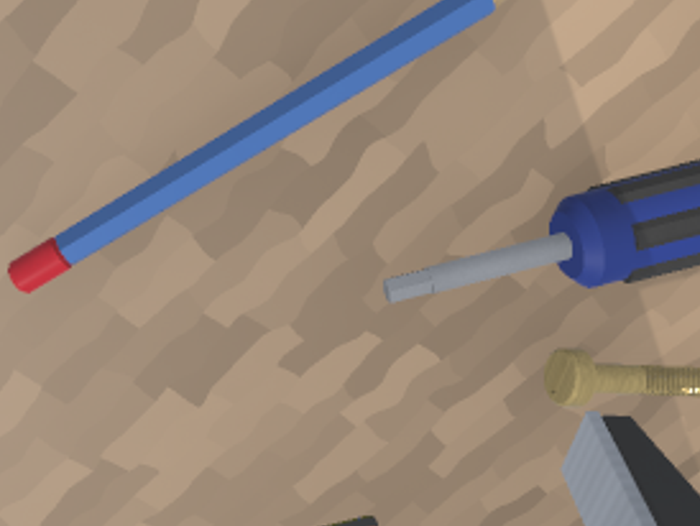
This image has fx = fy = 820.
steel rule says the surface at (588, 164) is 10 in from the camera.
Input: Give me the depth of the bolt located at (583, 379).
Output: 10.6 in from the camera.
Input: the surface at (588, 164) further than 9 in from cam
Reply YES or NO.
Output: YES
